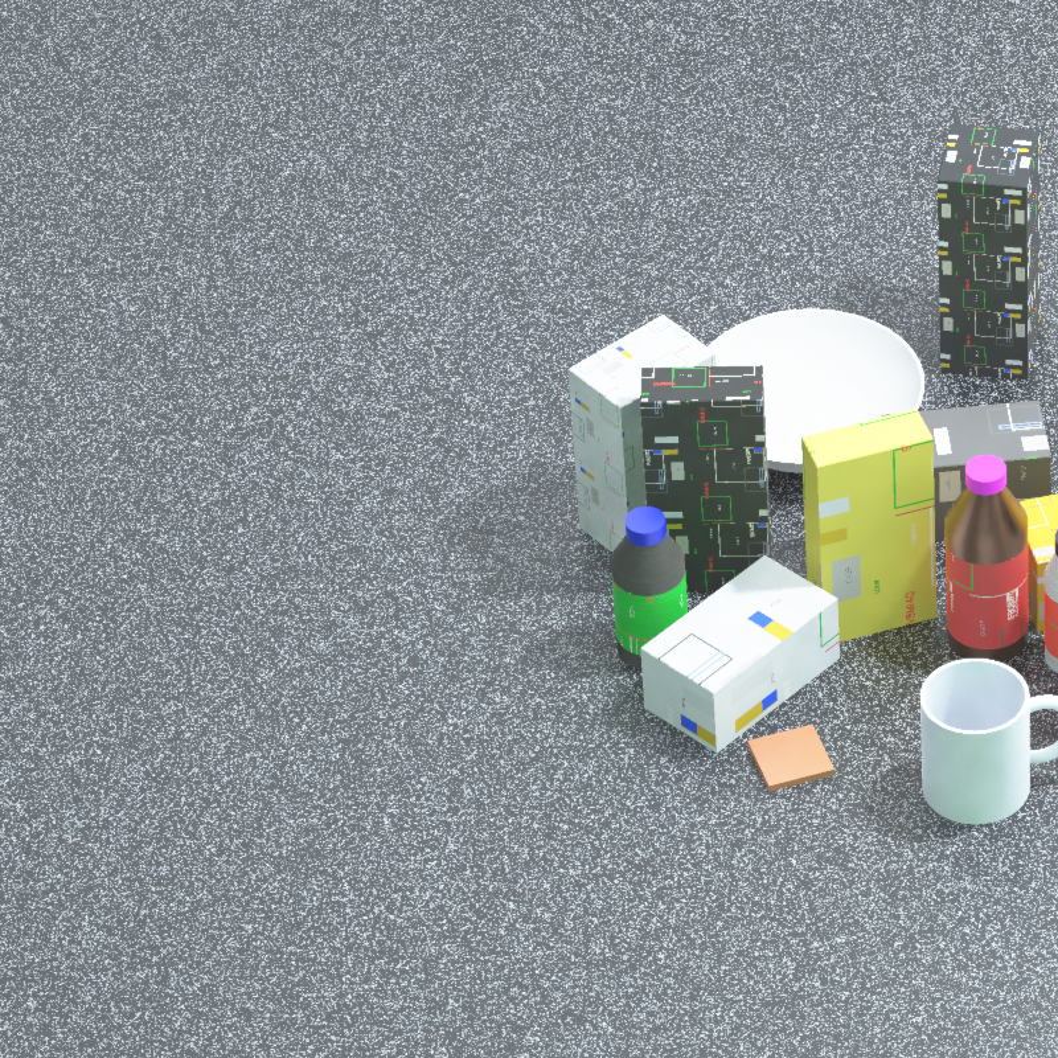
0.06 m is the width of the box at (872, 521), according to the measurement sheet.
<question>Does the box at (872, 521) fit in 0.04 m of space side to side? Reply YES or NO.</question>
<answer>NO</answer>
